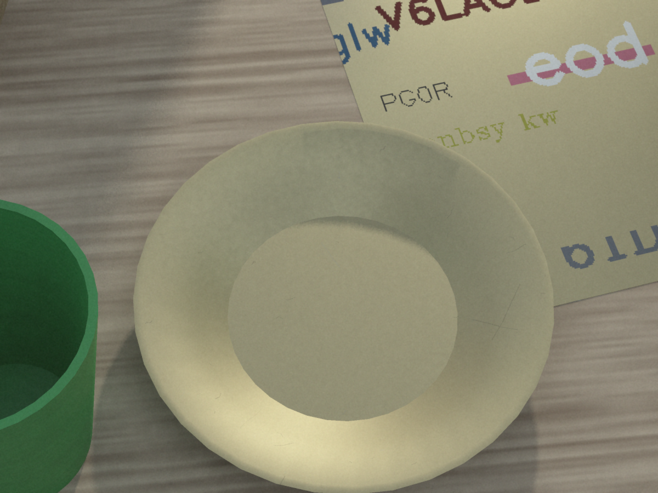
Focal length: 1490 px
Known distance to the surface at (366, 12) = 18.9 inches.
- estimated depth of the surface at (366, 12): 18.9 inches.
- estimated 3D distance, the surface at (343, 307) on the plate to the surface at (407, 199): 1.5 inches.
